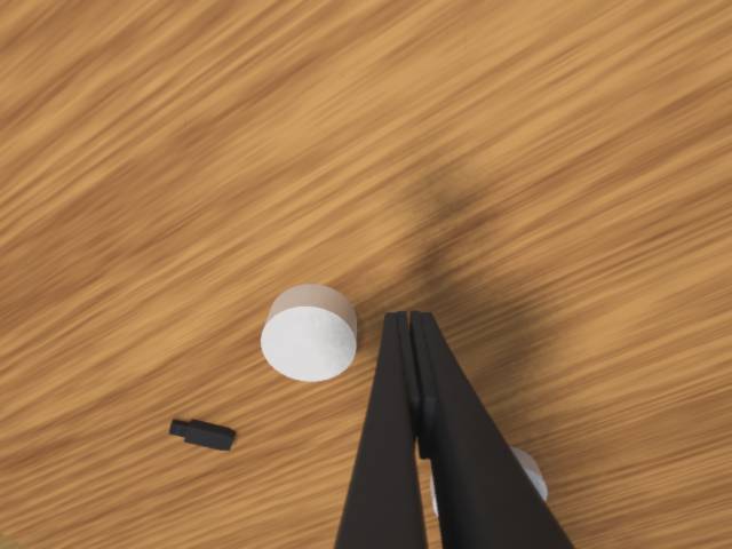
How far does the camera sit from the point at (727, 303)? ~10 inches
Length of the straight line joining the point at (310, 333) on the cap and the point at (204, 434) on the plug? ~5 inches
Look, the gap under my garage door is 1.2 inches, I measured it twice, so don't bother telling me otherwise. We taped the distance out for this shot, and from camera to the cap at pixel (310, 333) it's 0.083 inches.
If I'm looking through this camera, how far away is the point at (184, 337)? ~10 inches
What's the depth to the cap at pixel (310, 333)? 0.083 inches can't be right. It looks like about 9 inches.
